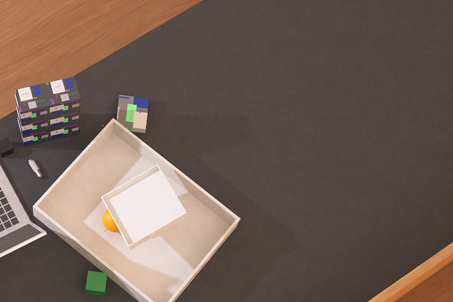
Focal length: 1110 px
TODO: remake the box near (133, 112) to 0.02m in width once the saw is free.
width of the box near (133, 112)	0.07m.
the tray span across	0.16m.
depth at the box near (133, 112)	2.79m.
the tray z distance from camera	2.65m.
